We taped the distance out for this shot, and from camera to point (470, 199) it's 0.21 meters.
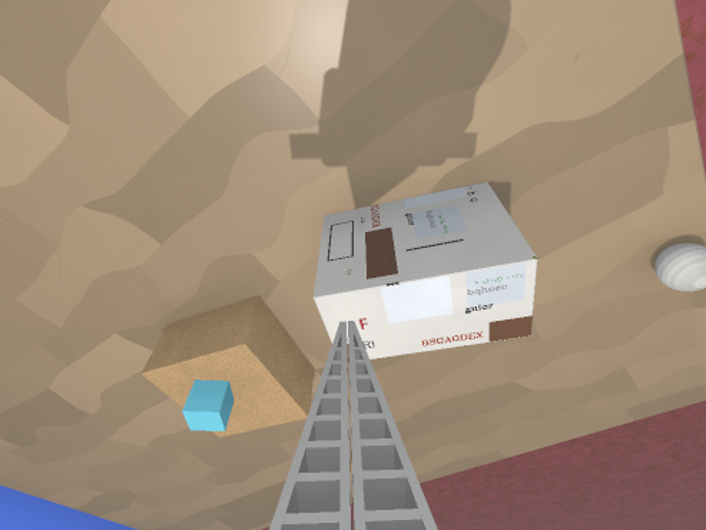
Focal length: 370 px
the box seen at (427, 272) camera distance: 0.17 meters
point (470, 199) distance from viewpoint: 0.21 meters
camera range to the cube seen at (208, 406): 0.248 meters
